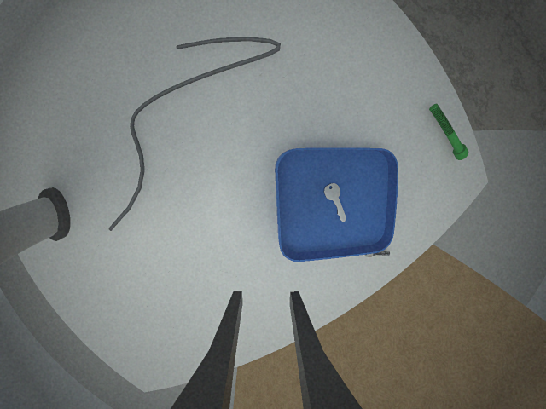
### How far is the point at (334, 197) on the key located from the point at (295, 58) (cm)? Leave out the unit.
17.2

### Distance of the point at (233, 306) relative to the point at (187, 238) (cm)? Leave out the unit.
15.7

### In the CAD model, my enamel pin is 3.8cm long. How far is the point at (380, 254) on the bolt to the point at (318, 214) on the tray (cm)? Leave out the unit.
10.5

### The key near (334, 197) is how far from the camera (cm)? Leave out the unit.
24.6

